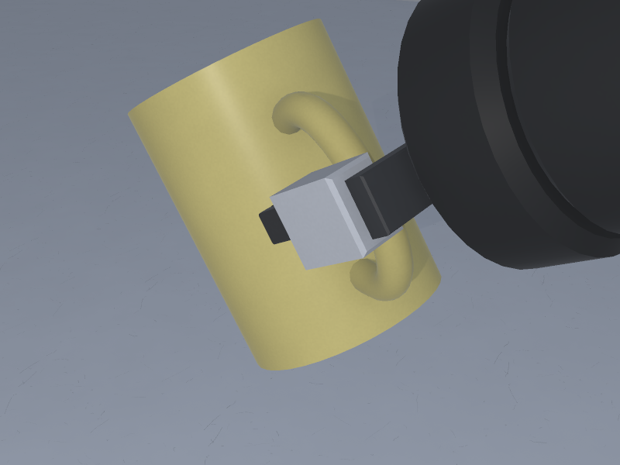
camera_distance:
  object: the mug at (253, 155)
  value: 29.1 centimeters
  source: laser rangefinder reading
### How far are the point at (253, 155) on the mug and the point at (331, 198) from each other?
8 centimeters

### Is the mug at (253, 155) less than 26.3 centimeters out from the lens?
No

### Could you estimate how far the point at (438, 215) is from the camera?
117.8 centimeters

